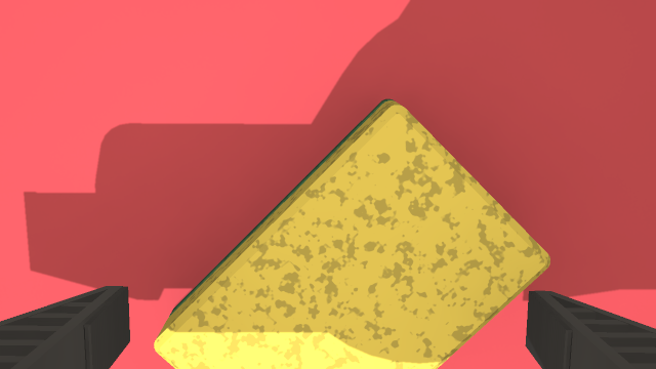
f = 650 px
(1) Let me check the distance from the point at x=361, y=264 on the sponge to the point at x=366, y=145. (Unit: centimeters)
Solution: The direct distance between the point at x=361, y=264 on the sponge and the point at x=366, y=145 works out to 3.1 centimetres.
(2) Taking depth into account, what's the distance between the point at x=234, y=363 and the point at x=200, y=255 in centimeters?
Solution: Between the point at x=234, y=363 and the point at x=200, y=255, the distance is 3.5 centimetres.
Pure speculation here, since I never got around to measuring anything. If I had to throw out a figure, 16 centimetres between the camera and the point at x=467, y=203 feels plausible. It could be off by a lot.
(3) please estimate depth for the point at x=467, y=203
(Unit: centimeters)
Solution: The camera sees the point at x=467, y=203 at a depth of 16.3 centimetres.
